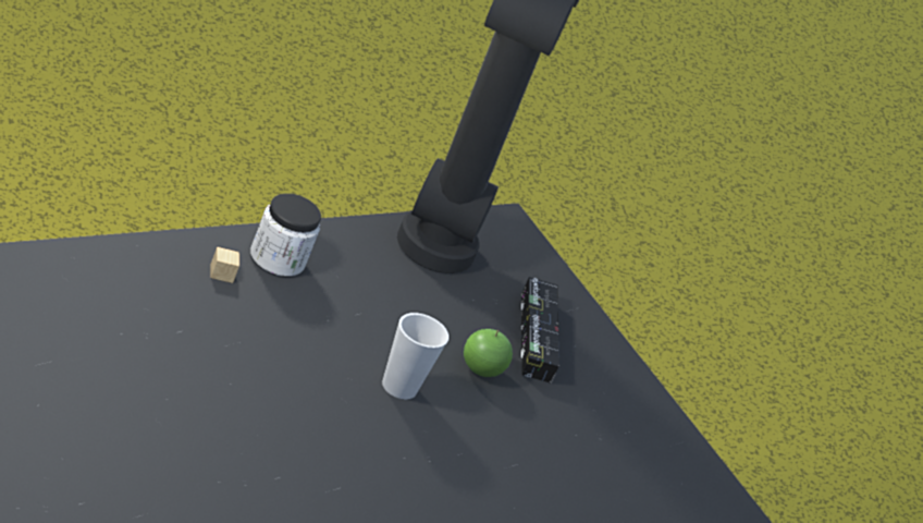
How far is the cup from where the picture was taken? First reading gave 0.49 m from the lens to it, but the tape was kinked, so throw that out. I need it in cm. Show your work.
Real size ~ 12.1 cm
Opposite edges: (392, 393), (430, 317)
Size in the image = sqrt((430 - 392)**2 + (393 - 317)**2) = 85 px
Focal length ~ 3350 px
Depth = focal length * real size / size in the image = 3350 * 12.1 / 85 = 476.9 cm
